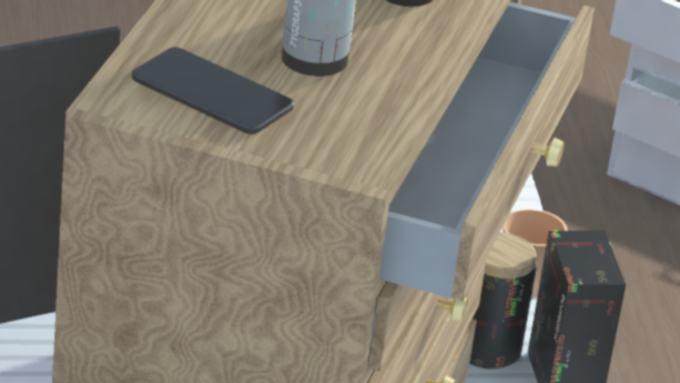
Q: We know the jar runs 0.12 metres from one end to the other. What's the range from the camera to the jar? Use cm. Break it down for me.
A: True span = 12.0 cm (given)
Edges: (491, 369), (514, 236)
Span in pixels = √((514 − 491)² + (369 − 236)²) = 135 px
Focal length ≈ 2890 px
Distance = focal length × true span / span in pixels = 2890 × 12.0 / 135 = 256.9 cm
